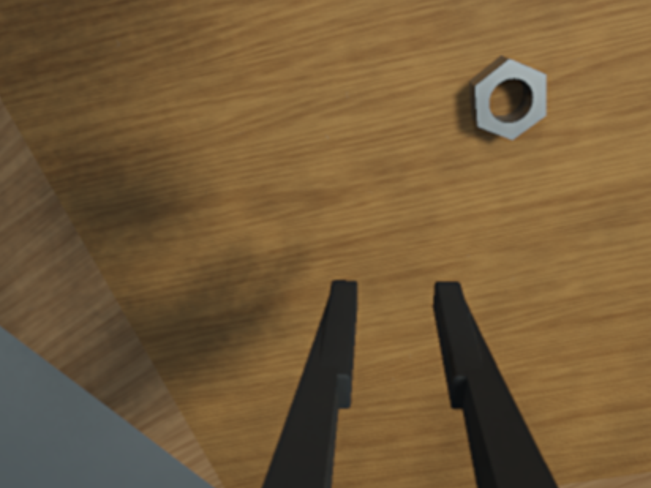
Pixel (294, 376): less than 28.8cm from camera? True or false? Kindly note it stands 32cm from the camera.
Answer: False.
